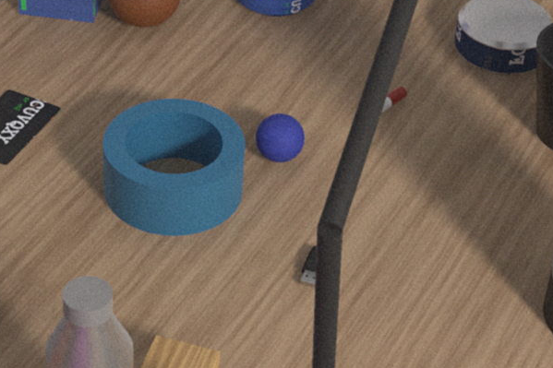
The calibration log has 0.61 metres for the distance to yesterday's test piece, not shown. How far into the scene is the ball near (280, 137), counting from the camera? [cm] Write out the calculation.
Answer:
Real size ≈ 3.9 cm
Endpoints: (256, 137), (304, 137)
Size in the image = 304 - 256 = 48 px
Focal length ≈ 1540 px
Depth = focal length * real size / size in the image = 1540 * 3.9 / 48 = 125.1 cm
